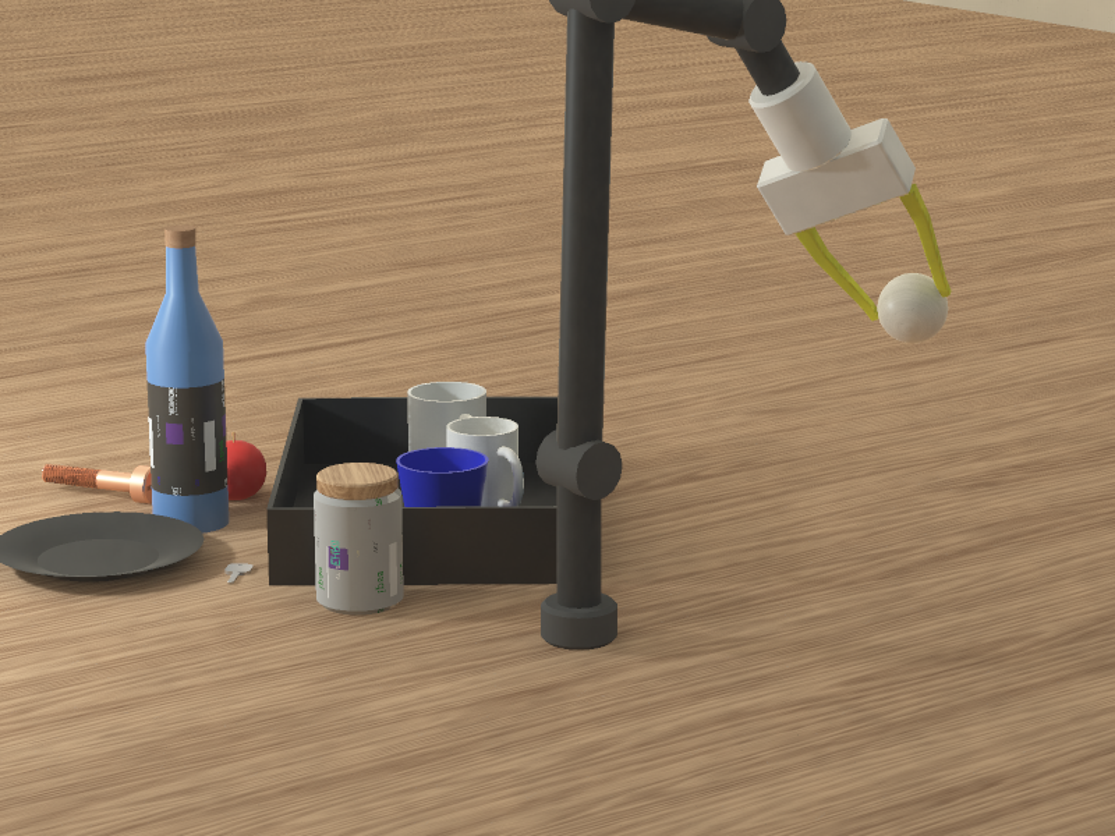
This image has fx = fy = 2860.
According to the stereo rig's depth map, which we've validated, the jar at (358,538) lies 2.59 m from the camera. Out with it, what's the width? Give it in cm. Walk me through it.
Depth = 259.0 cm, as given
Opposite edges: (315, 539), (402, 537)
Size in pixels = sqrt((402 - 315)**2 + (539 - 537)**2) = 87 px
Physical size = depth * size in pixels / focal length = 259.0 * 87 / 2860 = 7.9 cm
